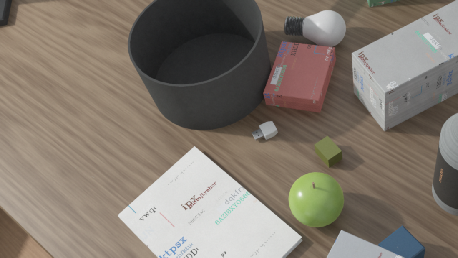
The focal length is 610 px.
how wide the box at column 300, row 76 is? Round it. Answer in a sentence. Edge to edge, the box at column 300, row 76 spans 8 centimetres.
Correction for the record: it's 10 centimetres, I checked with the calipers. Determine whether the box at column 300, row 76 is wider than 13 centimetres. No
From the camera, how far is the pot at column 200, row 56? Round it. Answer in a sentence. The camera sees the pot at column 200, row 56 at a depth of 112 centimetres.
